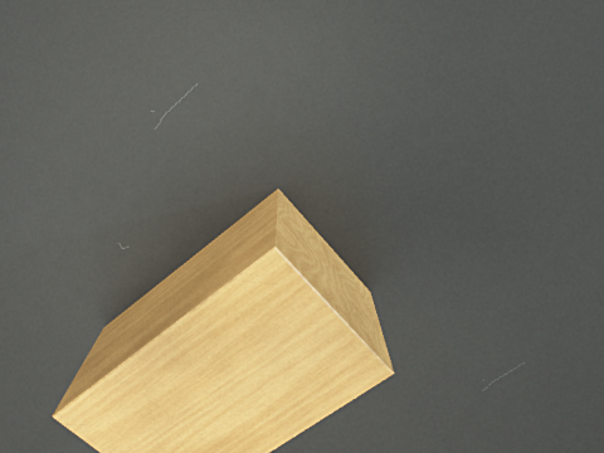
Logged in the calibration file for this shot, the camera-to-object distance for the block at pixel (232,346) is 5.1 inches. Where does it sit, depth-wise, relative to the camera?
5.1 inches.
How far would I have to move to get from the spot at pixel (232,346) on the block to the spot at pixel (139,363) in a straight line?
Approx. 1 inch.
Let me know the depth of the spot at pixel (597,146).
Approx. 6.1 inches.
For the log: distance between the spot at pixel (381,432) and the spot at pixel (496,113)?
Approx. 5 inches.
